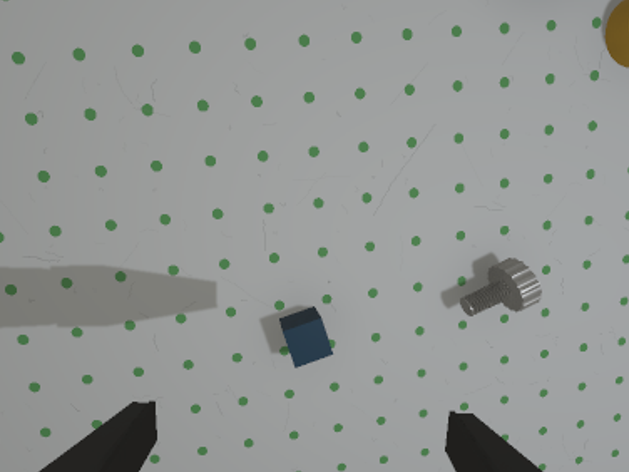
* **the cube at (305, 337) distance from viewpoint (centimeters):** 26.6
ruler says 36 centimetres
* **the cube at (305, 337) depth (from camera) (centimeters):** 36
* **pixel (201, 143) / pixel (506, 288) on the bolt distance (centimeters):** 33.1
